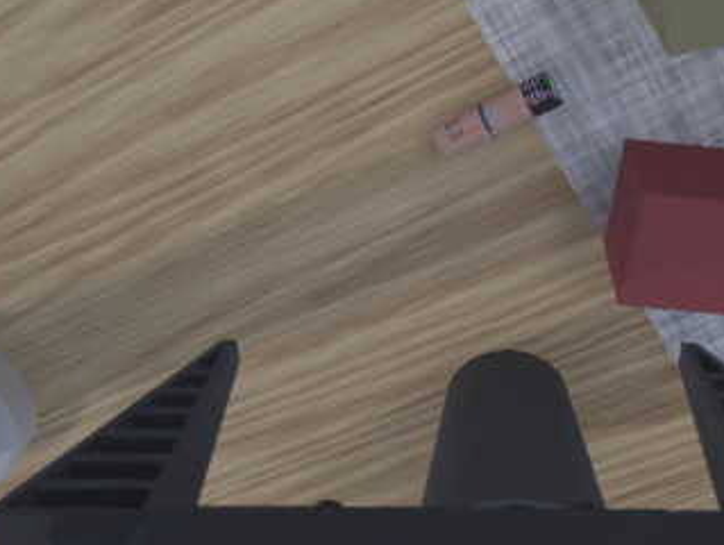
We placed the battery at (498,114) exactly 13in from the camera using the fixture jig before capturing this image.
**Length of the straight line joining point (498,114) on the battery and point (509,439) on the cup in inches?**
4.9in

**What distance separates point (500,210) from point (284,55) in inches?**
4.2in

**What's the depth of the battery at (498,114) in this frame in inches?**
13in

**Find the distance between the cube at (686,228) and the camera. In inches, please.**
12.2in

